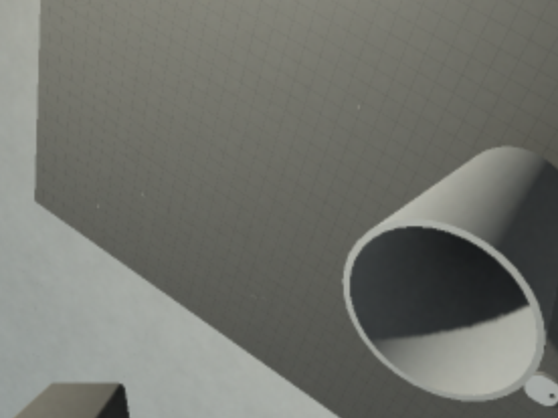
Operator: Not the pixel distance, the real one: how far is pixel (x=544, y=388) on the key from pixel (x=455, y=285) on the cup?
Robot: 10.2 cm
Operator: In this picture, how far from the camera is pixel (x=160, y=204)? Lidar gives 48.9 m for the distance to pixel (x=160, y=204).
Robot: 48.9 m can't be right. It looks like about 48.9 cm.
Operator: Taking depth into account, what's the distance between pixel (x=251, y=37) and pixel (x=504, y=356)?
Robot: 21.4 cm
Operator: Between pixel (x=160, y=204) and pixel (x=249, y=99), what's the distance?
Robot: 12.6 cm
